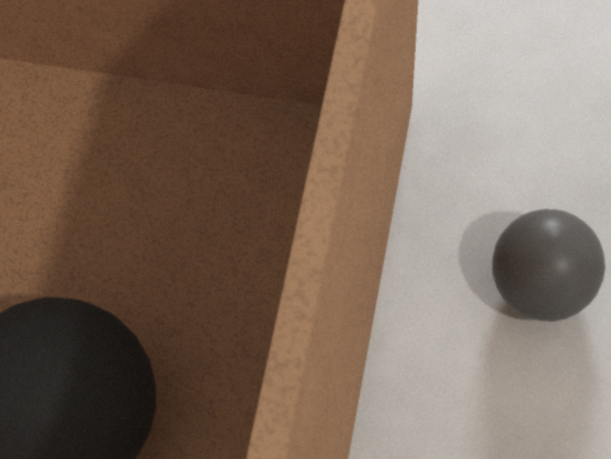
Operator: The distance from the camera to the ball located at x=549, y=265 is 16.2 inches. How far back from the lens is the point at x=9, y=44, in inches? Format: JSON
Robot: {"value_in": 18.8}
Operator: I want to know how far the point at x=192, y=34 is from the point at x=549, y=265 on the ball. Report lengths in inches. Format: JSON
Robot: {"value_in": 5.3}
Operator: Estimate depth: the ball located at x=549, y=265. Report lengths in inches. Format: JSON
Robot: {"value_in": 16.2}
